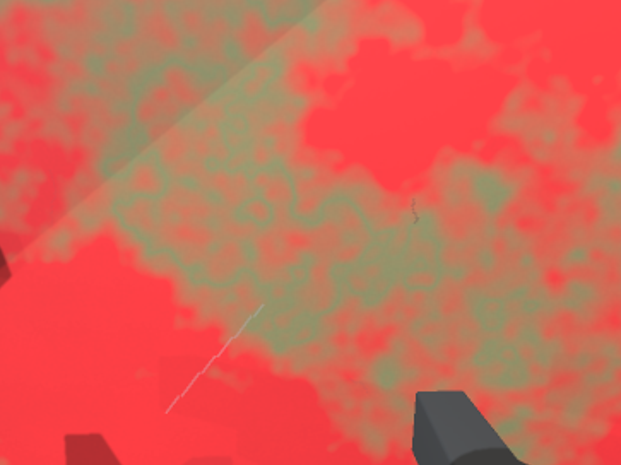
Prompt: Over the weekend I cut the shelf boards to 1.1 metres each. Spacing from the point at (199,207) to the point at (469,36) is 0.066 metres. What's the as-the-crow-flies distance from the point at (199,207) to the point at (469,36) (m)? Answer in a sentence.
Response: The straight-line distance between the point at (199,207) and the point at (469,36) is 0.066 metres.

